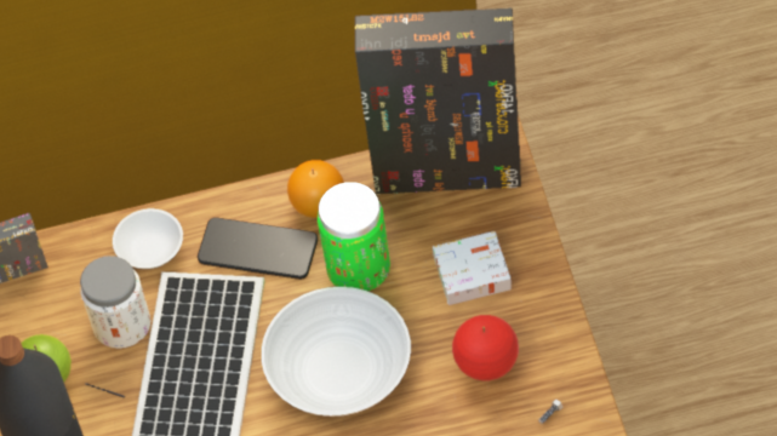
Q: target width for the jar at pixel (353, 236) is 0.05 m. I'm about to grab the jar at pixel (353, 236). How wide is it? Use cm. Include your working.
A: Depth ≈ 306.5 cm
Edges: (321, 242), (386, 233)
Span in pixels = √((386 − 321)² + (242 − 233)²) = 66 px
Focal length ≈ 2530 px
Physical span = depth × span in pixels ÷ focal length = 306.5 × 66 ÷ 2530 = 8.0 cm
